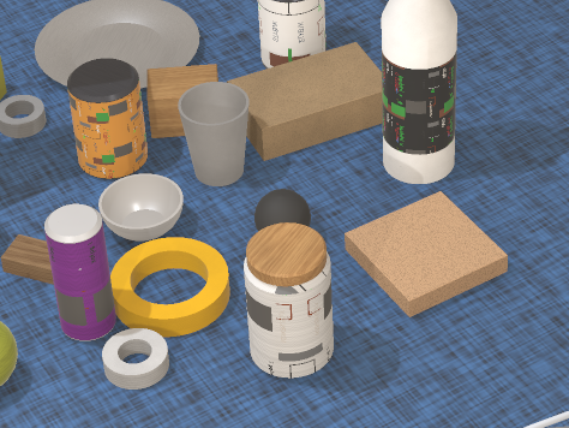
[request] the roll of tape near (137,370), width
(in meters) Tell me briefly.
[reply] 0.06 m or so.
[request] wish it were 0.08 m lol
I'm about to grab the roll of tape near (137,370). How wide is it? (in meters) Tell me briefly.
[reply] 0.06 m
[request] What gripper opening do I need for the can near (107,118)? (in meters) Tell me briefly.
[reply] About 0.07 m.
